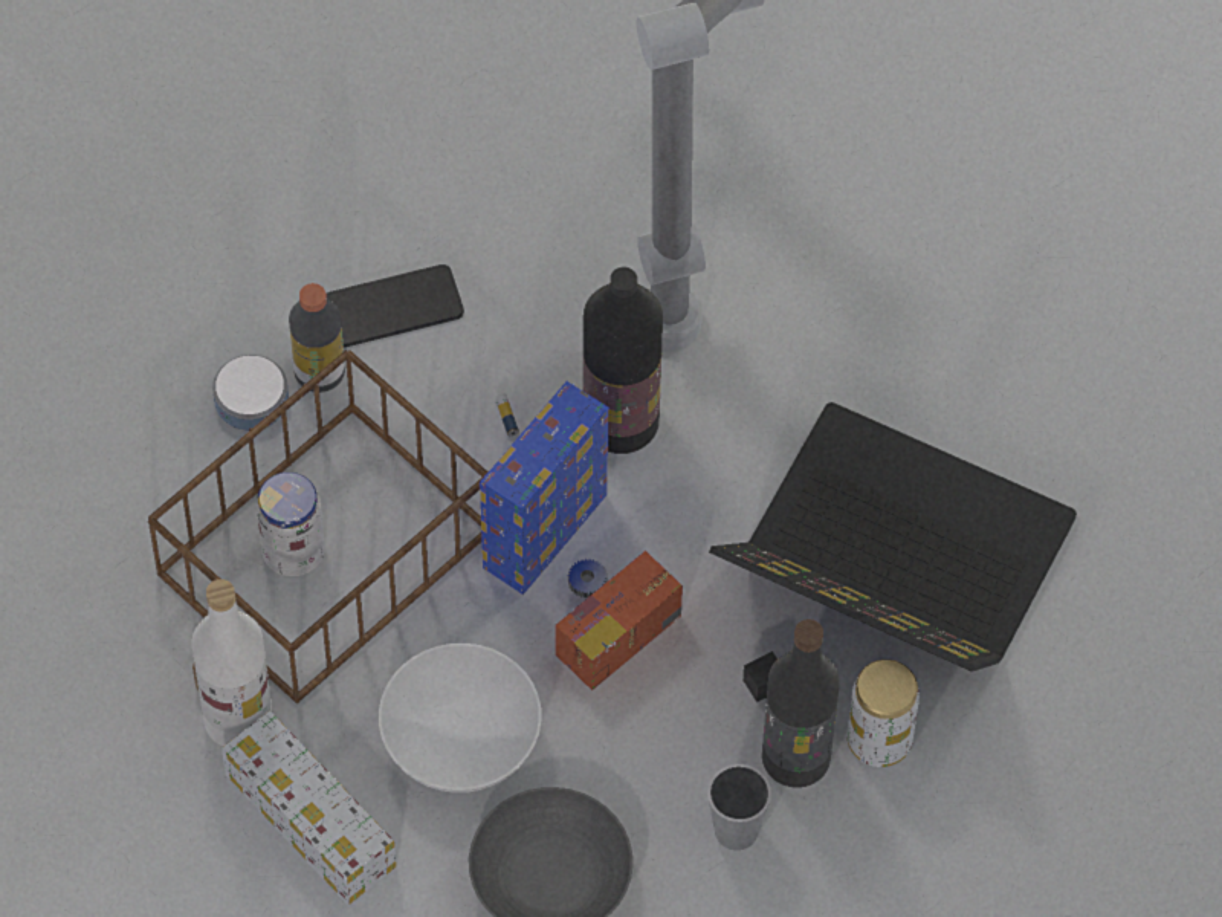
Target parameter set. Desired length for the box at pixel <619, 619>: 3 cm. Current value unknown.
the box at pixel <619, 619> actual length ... 15 cm
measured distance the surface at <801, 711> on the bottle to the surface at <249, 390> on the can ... 79 cm
